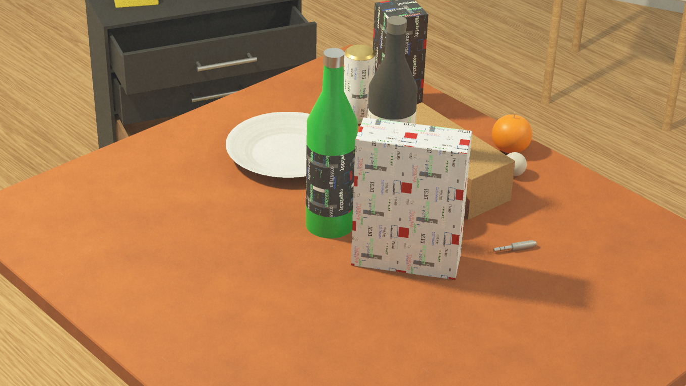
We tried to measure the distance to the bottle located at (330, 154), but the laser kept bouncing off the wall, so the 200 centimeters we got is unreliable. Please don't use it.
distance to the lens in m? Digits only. 1.96
